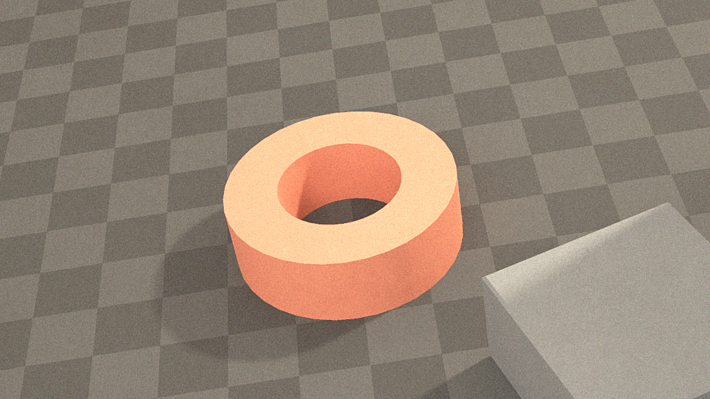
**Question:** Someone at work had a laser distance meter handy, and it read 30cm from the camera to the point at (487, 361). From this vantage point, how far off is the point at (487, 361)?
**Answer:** Measured from the camera, the point at (487, 361) is 30cm away.

